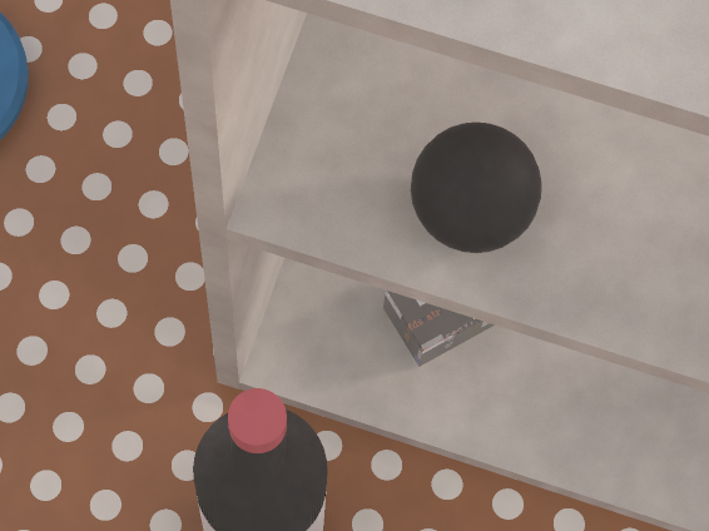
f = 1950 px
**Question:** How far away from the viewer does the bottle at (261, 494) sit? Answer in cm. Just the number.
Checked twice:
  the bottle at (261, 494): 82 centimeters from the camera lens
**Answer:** 82

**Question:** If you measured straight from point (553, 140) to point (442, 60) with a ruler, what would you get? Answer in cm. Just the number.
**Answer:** 5.7

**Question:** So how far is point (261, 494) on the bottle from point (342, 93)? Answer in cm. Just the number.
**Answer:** 17.1

